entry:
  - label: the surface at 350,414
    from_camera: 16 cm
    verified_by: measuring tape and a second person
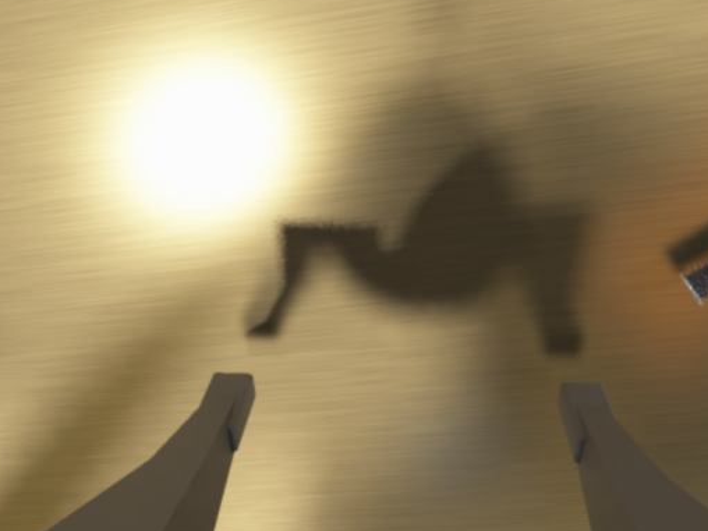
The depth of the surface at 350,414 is 16 cm.
